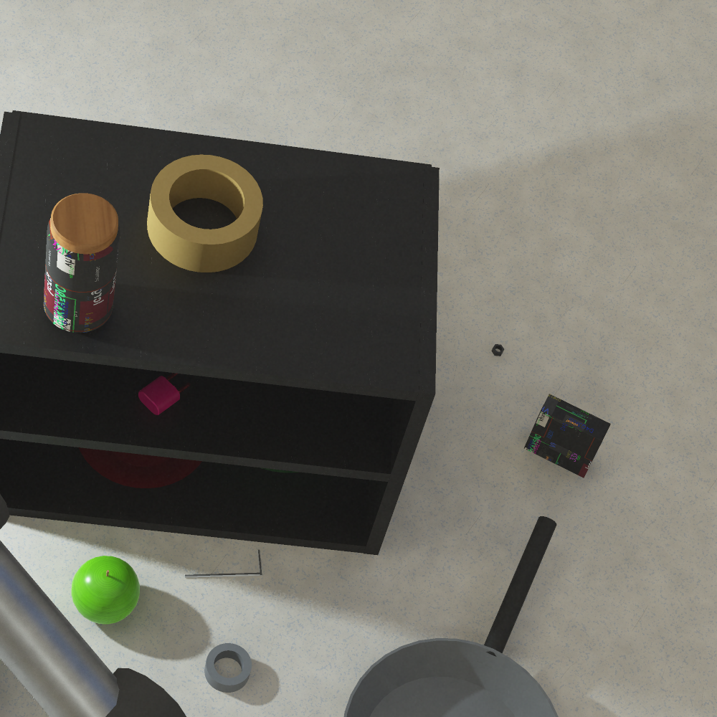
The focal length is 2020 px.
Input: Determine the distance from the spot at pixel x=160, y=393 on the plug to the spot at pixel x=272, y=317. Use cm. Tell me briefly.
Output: Just about 18 cm.
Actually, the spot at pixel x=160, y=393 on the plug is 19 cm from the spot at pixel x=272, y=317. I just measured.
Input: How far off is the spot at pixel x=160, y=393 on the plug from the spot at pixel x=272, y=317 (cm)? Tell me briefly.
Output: No need to estimate: it's 19 cm.
